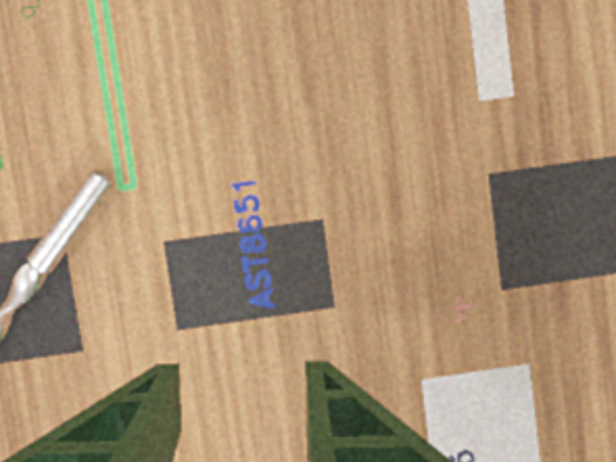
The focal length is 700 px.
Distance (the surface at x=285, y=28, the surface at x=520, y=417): 139 mm
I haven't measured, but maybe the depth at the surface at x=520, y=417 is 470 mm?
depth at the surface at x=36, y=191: 204 mm
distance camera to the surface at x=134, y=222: 207 mm
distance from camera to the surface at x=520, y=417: 223 mm
